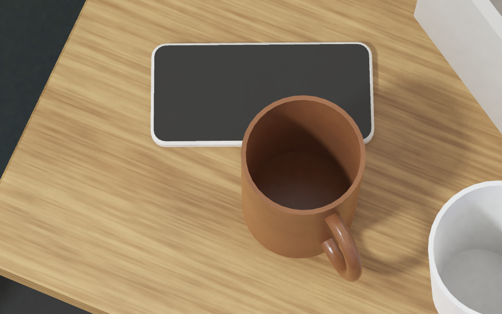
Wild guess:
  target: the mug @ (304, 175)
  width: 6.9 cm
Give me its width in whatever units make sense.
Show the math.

Depth ≈ 109.1 cm
Edge pixels: (241, 186), (359, 189)
Apparent size = sqrt((359 - 241)^2 + (189 - 186)^2) = 118 px
Focal length ≈ 1750 px
Actual size = depth * apparent size / focal length = 109.1 * 118 / 1750 = 7.4 cm
